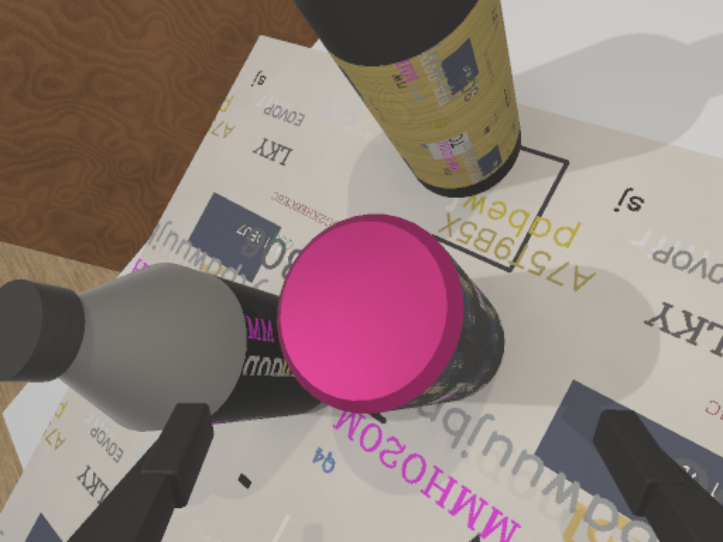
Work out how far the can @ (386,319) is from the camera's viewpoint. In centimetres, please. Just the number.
14.3
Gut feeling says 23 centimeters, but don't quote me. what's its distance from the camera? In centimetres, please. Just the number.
14.3
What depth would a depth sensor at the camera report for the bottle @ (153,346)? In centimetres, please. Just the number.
15.5
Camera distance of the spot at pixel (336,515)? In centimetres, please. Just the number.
25.8
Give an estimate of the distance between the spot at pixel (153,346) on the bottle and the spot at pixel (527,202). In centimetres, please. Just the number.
20.2
